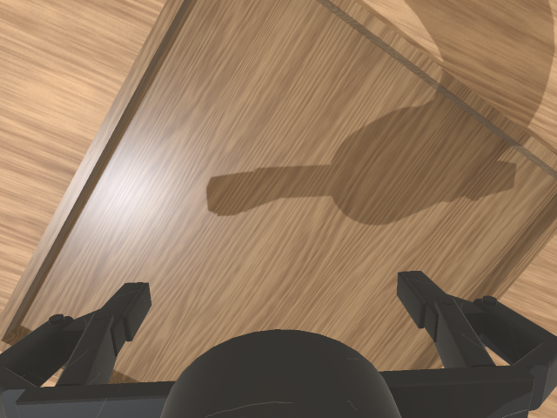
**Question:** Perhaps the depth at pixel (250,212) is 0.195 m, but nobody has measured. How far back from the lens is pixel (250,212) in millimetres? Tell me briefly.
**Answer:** Its depth is about 241 mm.

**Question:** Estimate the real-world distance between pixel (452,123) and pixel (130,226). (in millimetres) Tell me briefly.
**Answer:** Around 207 mm, point to point.

